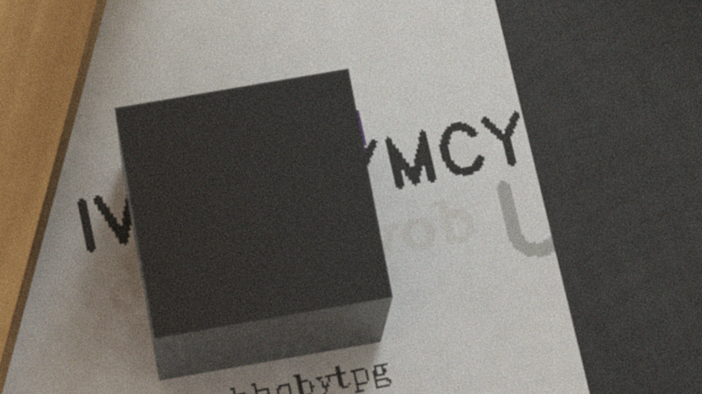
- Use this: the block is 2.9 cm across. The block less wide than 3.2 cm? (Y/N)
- Y
